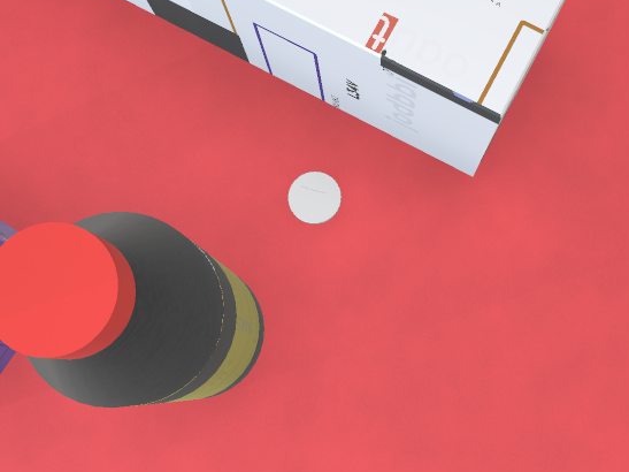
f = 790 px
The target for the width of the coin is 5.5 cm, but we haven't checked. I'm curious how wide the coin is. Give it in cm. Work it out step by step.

Depth ≈ 32.5 cm
Edges: (296, 179), (333, 216)
Size in pixels = √((333 − 296)² + (216 − 179)²) = 52 px
True size = depth × size in pixels / focal length = 32.5 × 52 / 790 = 2.1 cm
